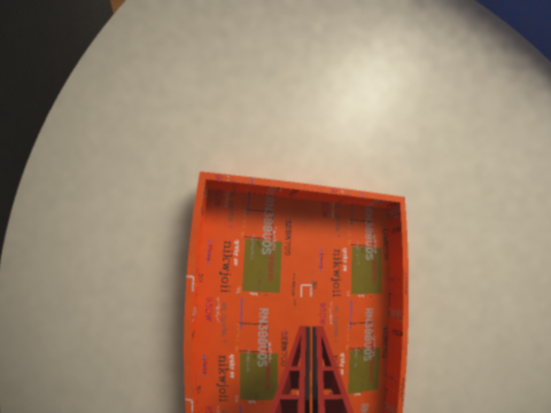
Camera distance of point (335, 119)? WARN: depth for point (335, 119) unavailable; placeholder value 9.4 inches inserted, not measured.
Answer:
7.4 inches
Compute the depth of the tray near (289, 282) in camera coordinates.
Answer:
5.9 inches
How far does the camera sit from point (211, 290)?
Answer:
5.6 inches
